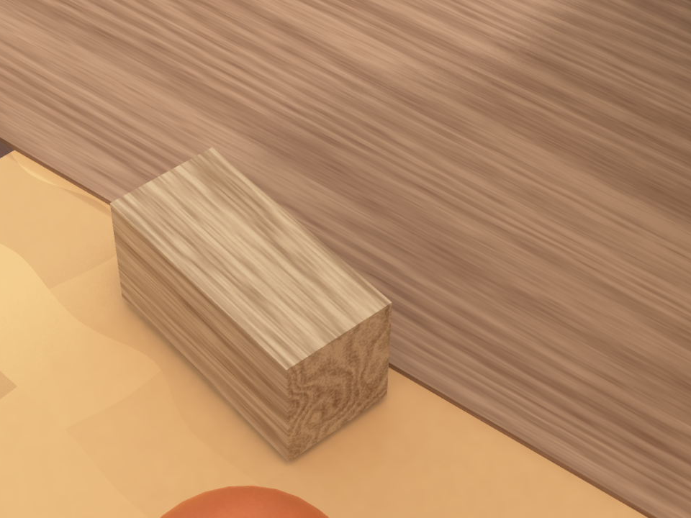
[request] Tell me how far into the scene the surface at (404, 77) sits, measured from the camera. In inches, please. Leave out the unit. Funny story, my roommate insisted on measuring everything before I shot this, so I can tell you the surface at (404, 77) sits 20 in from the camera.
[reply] 20
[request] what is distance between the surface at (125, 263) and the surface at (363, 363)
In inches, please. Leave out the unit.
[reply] 3
